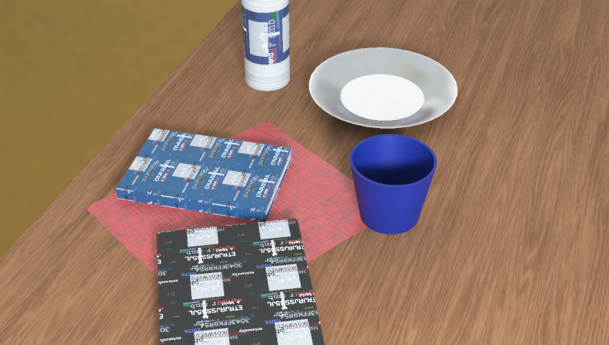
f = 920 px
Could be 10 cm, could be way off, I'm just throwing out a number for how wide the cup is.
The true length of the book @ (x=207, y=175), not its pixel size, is 17.7 cm.
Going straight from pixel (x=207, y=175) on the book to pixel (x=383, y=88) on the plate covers 29.1 cm.
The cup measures 8.2 cm across.
